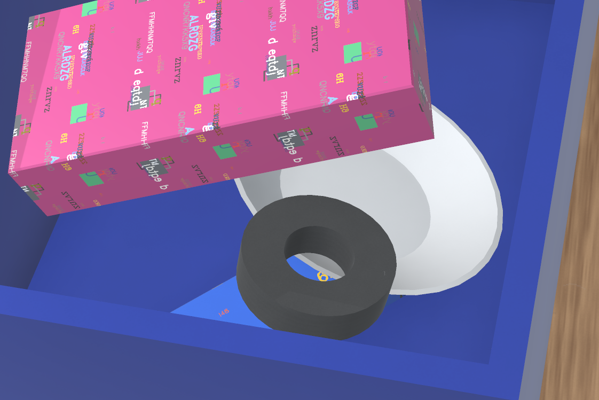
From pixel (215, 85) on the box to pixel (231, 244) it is 21 cm.
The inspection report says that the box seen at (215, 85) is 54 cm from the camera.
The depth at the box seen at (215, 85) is 54 cm.
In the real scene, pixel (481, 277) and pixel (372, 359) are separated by 30 cm, point to point.
